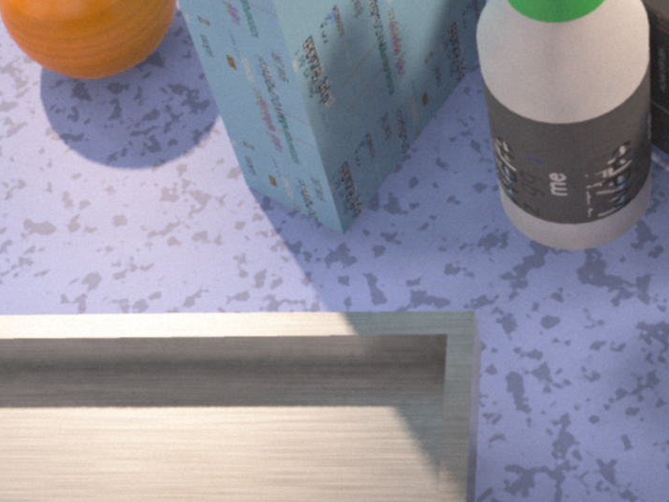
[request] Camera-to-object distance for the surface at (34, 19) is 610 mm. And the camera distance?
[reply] 610 mm
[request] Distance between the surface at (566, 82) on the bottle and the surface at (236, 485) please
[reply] ~165 mm
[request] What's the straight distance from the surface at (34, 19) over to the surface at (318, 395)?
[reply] ~169 mm
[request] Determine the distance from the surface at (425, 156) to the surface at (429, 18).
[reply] ~53 mm
